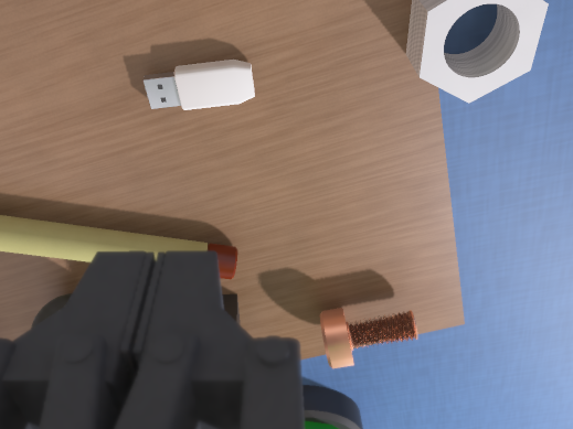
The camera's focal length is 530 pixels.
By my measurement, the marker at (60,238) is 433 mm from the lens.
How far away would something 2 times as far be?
866 mm
